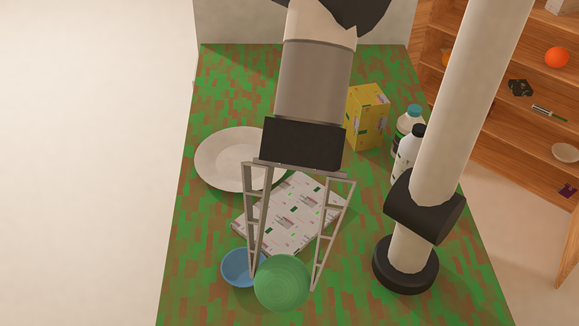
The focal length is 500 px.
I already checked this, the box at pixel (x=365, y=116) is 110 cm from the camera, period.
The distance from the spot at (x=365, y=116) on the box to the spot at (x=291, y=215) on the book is 28.1 cm.
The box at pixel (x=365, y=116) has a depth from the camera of 110 cm.
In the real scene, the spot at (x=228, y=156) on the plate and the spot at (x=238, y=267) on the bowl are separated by 30.2 cm, point to point.
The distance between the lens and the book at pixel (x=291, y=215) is 101 cm.
